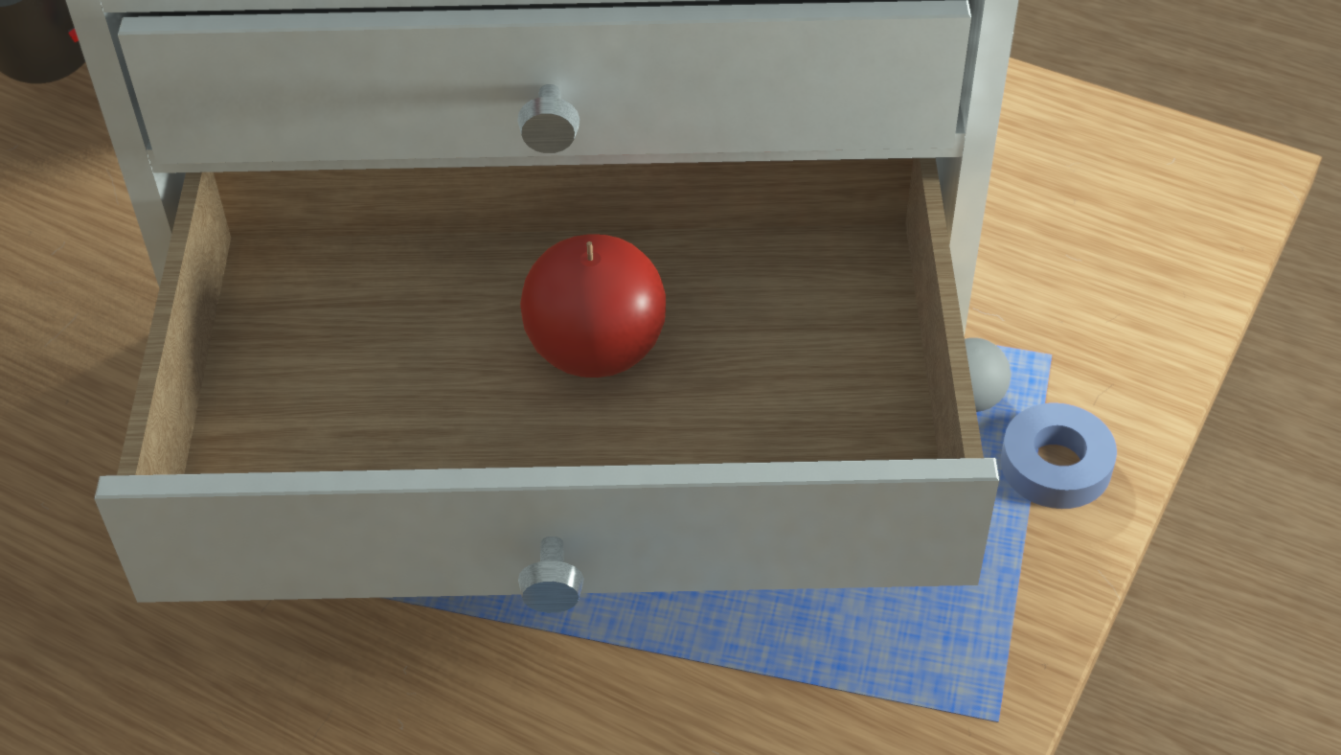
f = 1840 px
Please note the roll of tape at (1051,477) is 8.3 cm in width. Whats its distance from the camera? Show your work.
True size = 8.3 cm, as given
Edges: (1004, 442), (1113, 469)
Size in pixels = sqrt((1113 - 1004)^2 + (469 - 442)^2) = 112 px
Distance from the camera = focal length * true size / size in pixels = 1840 * 8.3 / 112 = 136.4 cm
